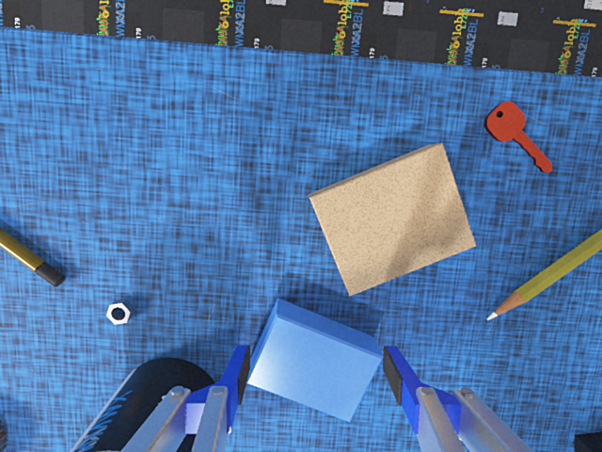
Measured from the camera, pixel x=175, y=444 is 12.4 centimeters away.
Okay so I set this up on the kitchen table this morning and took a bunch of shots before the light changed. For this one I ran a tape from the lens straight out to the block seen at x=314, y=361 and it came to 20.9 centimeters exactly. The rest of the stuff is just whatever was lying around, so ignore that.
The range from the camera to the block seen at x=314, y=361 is 20.9 centimeters.
